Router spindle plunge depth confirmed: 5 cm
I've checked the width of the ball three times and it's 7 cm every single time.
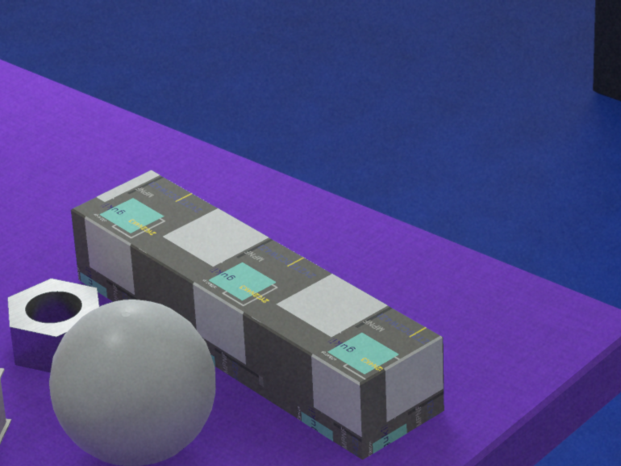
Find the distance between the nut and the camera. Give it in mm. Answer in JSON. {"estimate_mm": 1167}
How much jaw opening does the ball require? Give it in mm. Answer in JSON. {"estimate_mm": 70}
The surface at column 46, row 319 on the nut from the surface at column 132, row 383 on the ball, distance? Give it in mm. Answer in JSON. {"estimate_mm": 141}
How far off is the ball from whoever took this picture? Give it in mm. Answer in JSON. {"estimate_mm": 1038}
